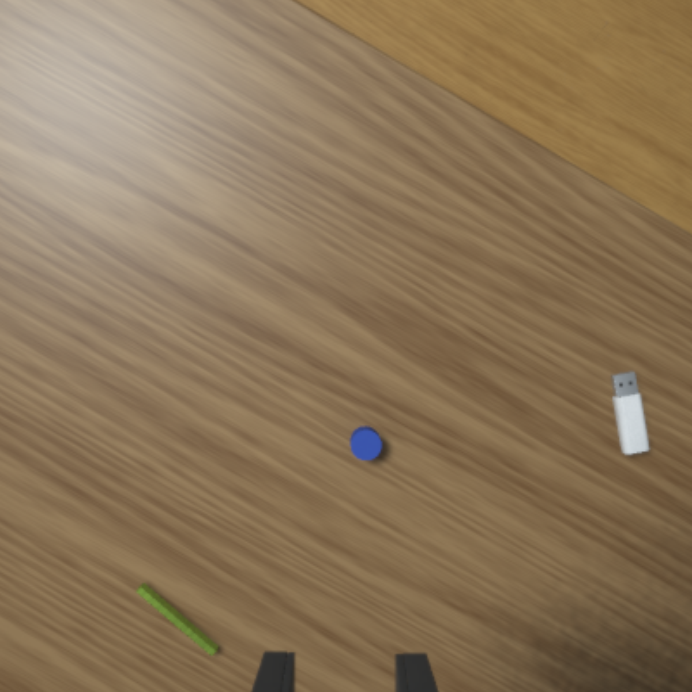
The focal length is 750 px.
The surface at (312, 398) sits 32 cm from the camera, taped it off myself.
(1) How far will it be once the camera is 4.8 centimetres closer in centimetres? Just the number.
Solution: 27.2
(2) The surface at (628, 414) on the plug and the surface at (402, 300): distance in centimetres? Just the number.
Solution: 10.5
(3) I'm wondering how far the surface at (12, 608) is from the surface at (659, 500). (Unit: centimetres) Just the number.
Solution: 28.4
